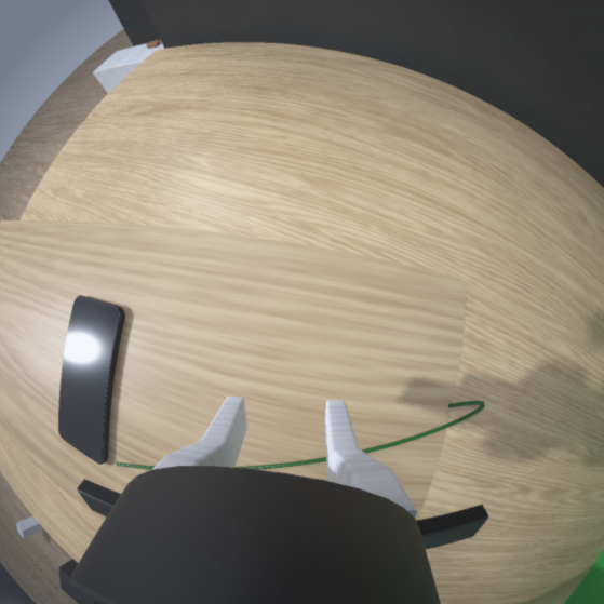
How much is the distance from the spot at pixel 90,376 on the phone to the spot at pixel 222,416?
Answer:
approx. 17.7 centimetres
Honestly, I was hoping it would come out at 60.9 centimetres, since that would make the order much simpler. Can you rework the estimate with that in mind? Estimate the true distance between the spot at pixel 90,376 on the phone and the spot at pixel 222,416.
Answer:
approx. 17.7 centimetres
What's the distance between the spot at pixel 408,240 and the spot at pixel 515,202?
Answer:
approx. 13.8 centimetres
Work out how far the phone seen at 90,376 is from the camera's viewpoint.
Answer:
approx. 18.1 centimetres
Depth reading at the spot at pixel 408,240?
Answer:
approx. 19.6 centimetres
